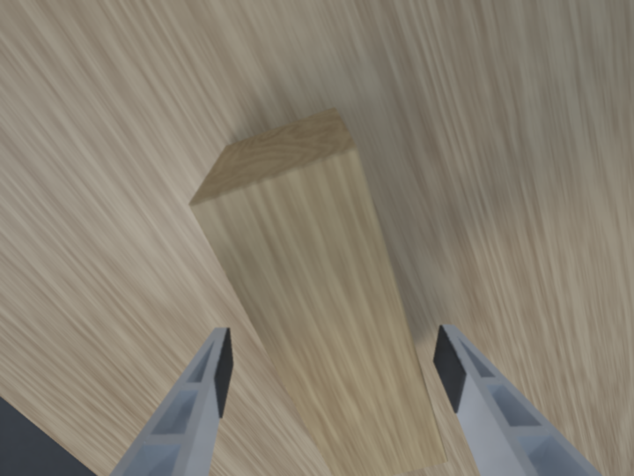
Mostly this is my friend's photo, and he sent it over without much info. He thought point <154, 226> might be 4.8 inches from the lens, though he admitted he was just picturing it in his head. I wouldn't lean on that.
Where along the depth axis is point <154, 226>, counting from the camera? 6.5 inches.
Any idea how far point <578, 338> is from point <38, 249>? 10.3 inches.
